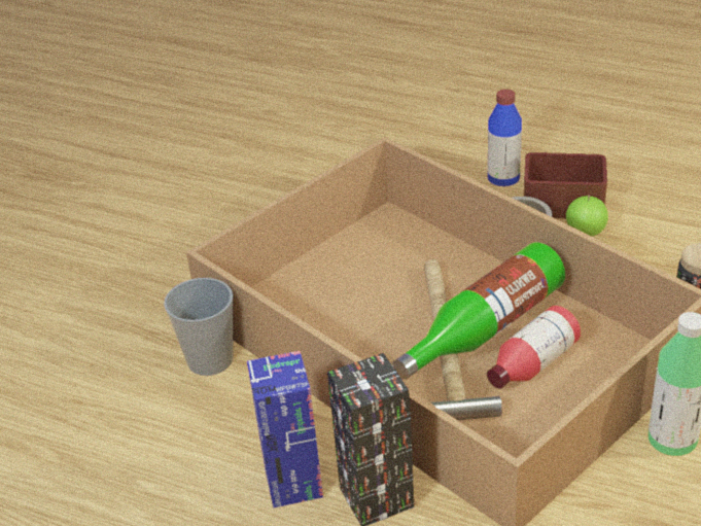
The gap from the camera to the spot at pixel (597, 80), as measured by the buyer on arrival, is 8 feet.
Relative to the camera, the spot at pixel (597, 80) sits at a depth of 8 feet.
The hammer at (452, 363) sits 5.7 feet from the camera.
